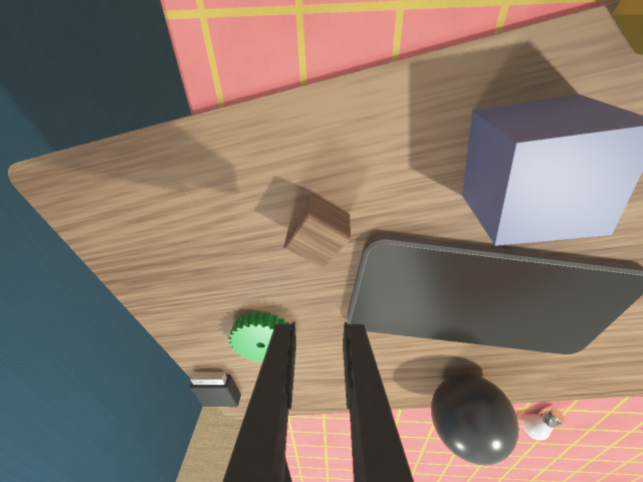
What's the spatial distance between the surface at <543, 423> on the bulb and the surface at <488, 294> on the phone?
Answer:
approximately 17.7 cm
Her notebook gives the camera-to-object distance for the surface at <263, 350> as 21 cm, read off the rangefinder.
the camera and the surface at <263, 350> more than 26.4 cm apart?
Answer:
nope
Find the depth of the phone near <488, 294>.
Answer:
approximately 17 cm
